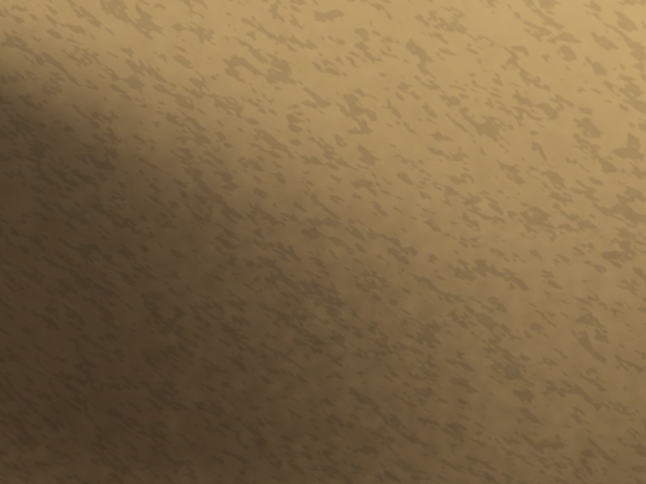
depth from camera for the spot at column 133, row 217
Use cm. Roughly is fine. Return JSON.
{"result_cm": 33}
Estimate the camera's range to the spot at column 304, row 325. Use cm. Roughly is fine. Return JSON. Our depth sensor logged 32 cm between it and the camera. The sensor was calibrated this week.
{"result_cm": 32}
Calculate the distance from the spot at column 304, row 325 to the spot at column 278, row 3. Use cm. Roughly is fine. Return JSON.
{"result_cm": 5}
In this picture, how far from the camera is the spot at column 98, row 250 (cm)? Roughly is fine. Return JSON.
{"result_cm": 33}
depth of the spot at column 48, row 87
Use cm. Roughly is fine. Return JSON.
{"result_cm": 31}
